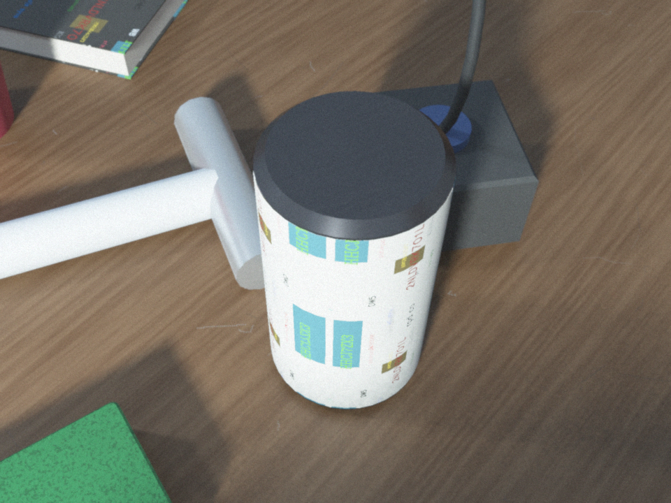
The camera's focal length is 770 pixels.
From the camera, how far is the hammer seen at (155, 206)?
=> approximately 36.2 centimetres
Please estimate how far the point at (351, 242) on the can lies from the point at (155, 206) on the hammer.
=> approximately 15.9 centimetres
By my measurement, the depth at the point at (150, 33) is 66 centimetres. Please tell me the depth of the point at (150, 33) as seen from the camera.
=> 66 centimetres
